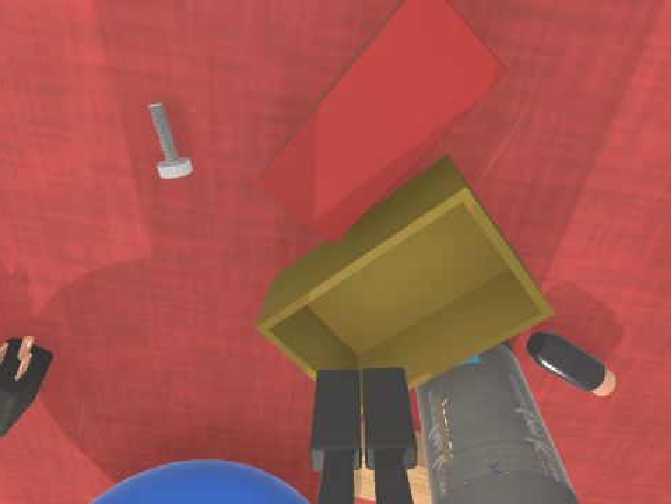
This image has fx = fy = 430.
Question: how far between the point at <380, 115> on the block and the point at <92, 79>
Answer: around 5 inches

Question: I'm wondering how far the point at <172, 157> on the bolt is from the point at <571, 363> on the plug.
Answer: around 8.9 inches

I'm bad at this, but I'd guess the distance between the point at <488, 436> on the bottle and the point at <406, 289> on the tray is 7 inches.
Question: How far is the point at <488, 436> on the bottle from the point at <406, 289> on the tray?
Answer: around 3.2 inches

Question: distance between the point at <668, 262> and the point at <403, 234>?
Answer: around 6 inches

